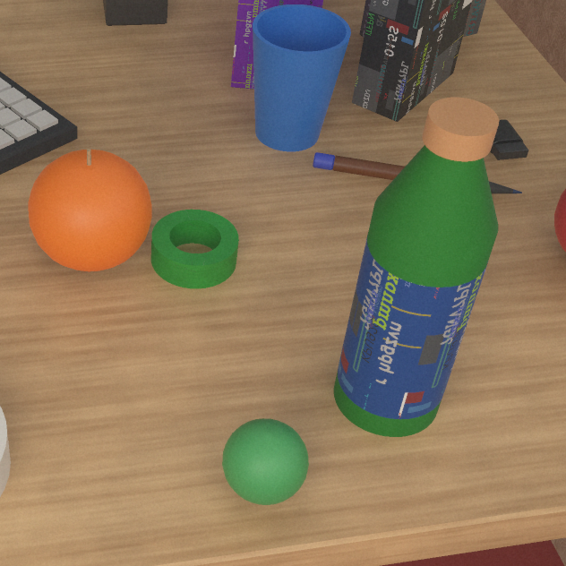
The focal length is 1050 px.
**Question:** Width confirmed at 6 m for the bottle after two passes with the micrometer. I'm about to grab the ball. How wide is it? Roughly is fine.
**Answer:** 4 cm

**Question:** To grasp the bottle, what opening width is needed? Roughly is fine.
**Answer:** Roughly 6 cm. The 6 m figure must have the wrong number or unit.

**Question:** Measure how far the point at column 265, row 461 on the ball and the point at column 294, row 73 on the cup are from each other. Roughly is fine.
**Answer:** 30 cm

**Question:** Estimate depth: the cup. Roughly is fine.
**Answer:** 69 cm

